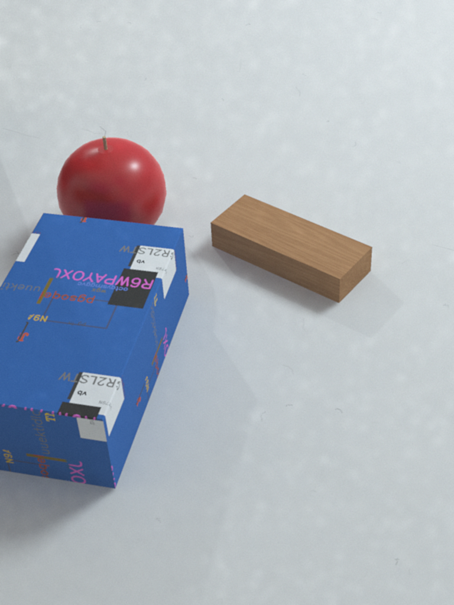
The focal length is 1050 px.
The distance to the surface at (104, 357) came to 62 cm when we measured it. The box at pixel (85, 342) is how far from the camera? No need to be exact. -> 63 cm
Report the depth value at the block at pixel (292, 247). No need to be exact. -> 75 cm
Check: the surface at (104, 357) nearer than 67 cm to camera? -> yes
